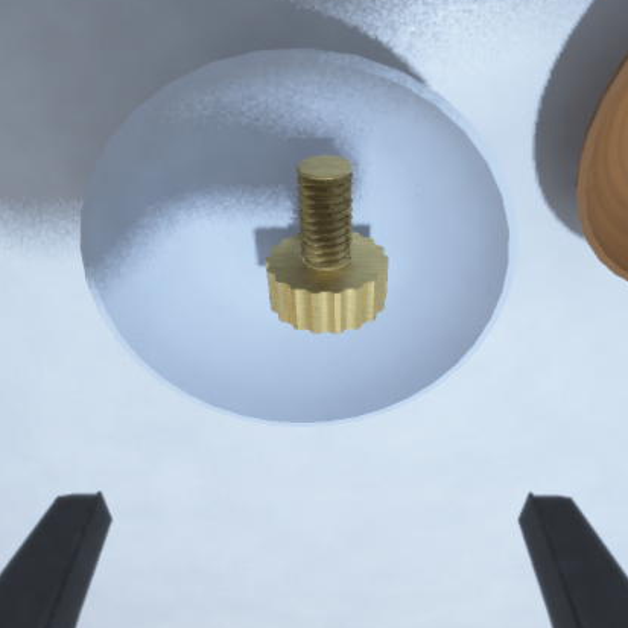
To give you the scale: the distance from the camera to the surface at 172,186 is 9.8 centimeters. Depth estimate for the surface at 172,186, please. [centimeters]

9.8 centimeters

